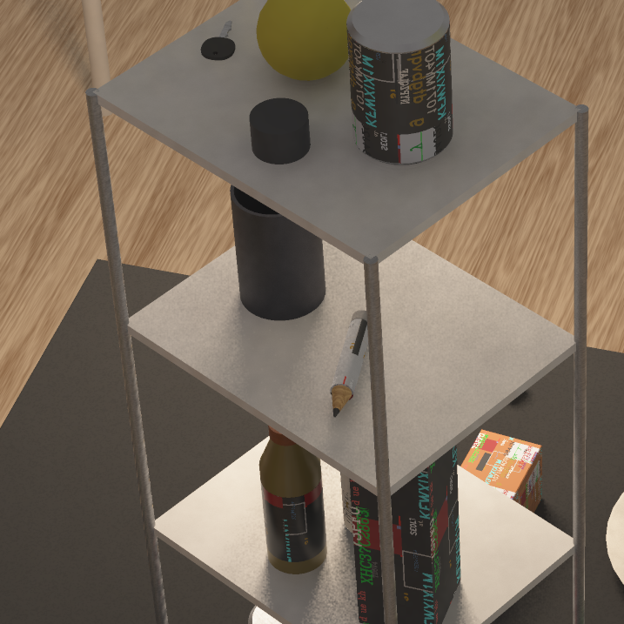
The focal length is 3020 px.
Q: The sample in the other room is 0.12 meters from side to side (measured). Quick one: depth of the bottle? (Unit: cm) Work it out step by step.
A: Physical span ≈ 5.1 cm
Edges: (262, 501), (323, 496)
Span in pixels = √((323 - 262)² + (501 - 496)²) = 61 px
Distance from the camera = focal length · physical span / span in pixels = 3020 · 5.1 / 61 = 252.5 cm
